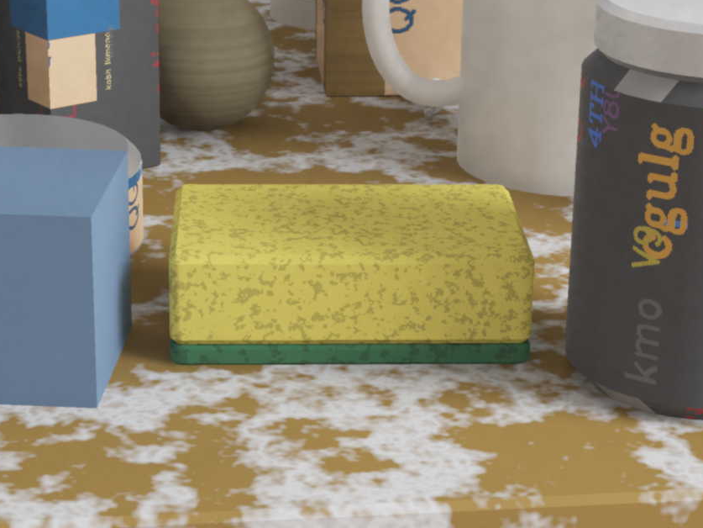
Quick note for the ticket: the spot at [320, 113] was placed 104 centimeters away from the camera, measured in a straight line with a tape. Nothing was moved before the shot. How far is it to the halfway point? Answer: 52 centimeters.
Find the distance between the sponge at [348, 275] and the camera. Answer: 71.6 centimeters.
